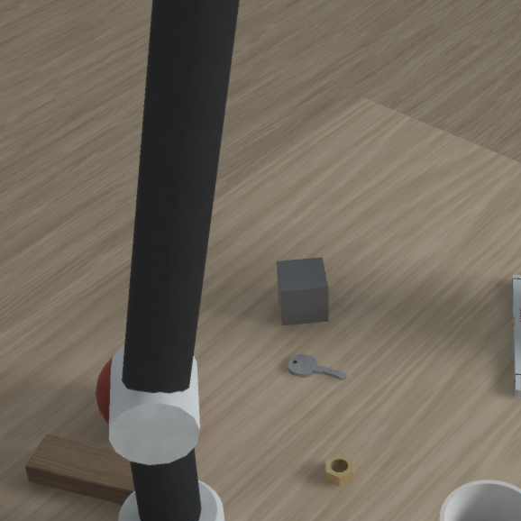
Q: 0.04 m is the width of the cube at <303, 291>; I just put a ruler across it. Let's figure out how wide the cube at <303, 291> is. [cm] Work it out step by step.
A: Actual span = 4.0 cm (given)
So the width is 4.0 cm.
